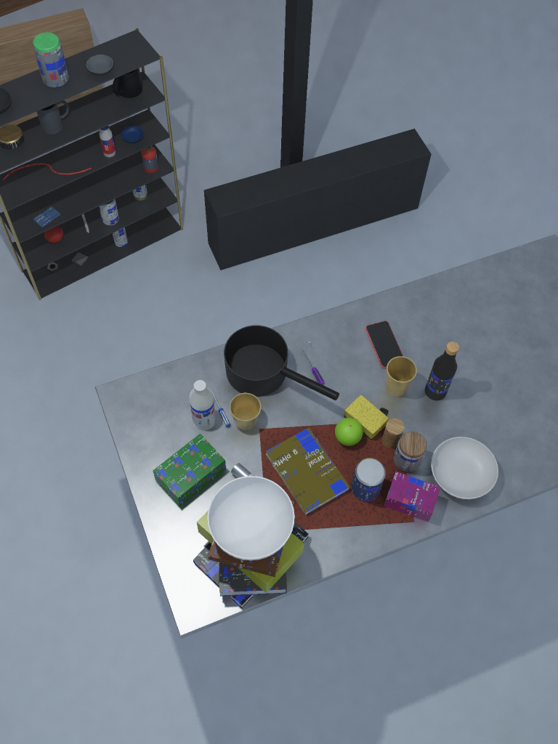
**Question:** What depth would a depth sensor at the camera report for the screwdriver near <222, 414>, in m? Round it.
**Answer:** 2.2 metres, roughly.

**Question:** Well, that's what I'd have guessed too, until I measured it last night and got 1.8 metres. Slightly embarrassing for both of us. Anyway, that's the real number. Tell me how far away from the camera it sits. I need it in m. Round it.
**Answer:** I'll go with the given 1.8 metres.

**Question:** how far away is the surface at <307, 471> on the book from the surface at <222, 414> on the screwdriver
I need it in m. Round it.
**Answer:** It comes to 0.2 metres.

